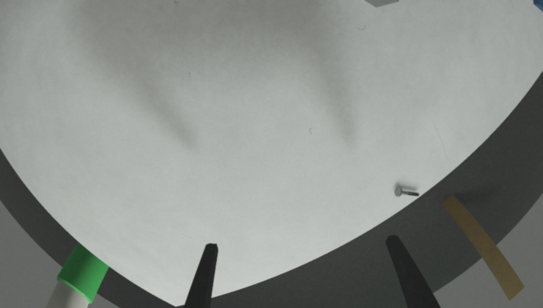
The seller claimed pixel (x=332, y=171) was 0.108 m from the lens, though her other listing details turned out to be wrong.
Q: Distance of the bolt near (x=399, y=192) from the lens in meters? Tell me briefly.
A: Roughly 0.137 m.
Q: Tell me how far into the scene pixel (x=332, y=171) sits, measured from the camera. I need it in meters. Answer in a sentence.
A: Pixel (x=332, y=171) sits about 0.134 m away.
